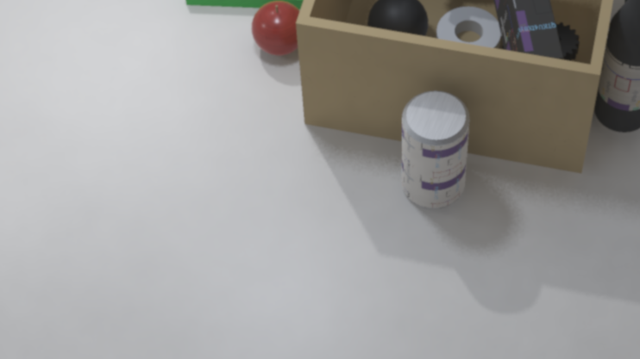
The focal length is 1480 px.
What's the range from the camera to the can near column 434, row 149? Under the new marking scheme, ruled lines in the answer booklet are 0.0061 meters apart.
The can near column 434, row 149 is at a depth of 1.43 meters.
